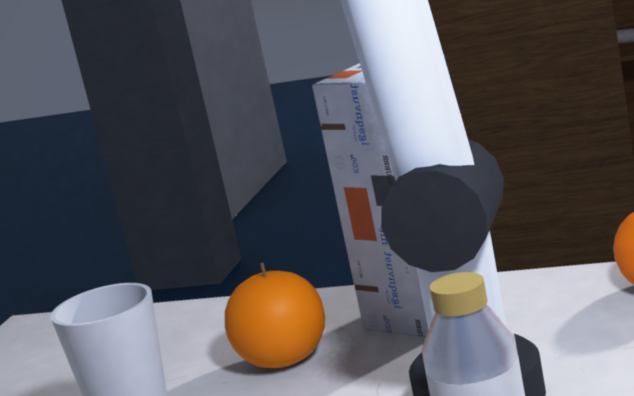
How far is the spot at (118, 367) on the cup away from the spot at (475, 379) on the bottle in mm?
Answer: 248 millimetres
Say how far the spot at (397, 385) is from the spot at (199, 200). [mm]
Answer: 2388 millimetres
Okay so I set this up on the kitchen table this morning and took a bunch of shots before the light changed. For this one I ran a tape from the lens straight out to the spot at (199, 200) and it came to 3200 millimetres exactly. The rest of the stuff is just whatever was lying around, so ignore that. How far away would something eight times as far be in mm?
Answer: 25600 millimetres
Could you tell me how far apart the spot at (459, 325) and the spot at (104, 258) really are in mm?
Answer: 3108 millimetres
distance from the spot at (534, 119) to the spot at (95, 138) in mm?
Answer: 3412 millimetres
